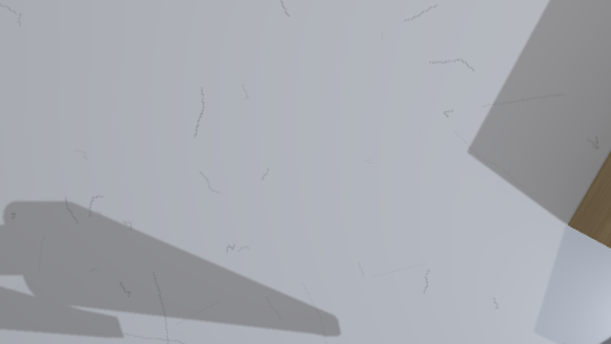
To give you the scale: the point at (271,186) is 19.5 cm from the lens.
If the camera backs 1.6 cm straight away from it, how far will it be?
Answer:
21.1 cm
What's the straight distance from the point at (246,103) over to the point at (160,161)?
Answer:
3.5 cm
